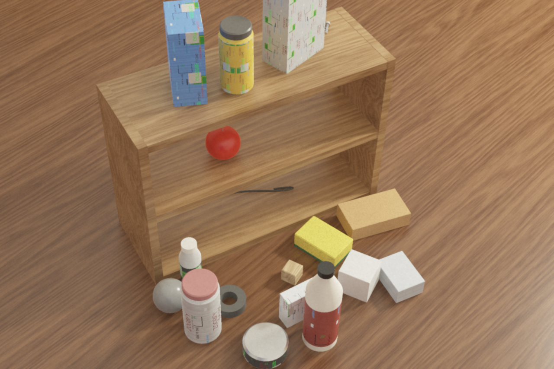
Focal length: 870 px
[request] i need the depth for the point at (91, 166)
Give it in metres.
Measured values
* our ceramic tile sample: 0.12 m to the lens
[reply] 1.96
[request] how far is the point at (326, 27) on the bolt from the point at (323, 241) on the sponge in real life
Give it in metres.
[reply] 0.43
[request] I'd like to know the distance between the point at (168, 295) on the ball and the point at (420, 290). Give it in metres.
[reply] 0.49
